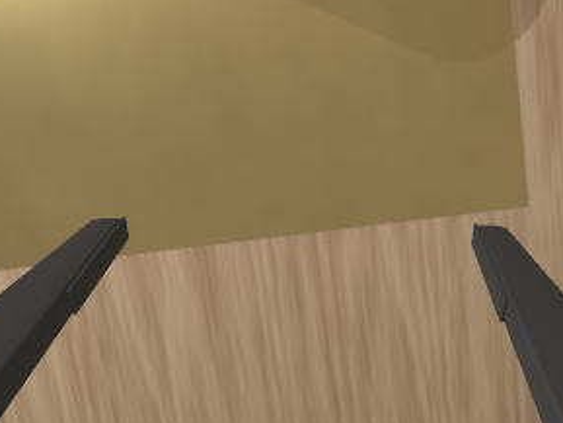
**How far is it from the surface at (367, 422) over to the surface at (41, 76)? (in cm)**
29.7 cm

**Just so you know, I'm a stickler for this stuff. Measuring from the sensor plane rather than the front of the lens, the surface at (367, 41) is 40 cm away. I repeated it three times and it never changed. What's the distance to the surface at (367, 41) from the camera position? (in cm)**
40 cm

